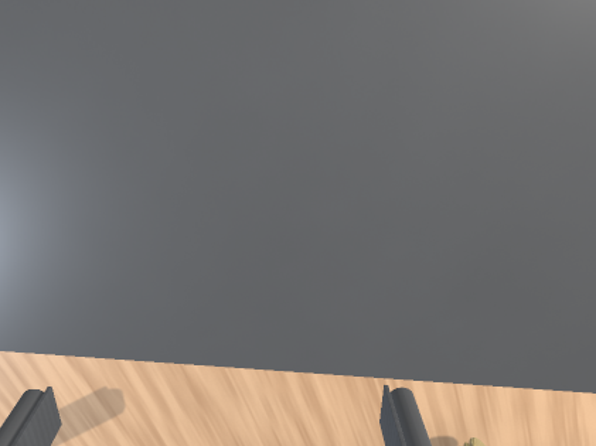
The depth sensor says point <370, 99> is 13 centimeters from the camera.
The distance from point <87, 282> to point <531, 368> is 16 centimeters.
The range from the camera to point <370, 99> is 13 centimeters.
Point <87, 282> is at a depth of 15 centimeters.
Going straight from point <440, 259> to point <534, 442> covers 10 centimeters.
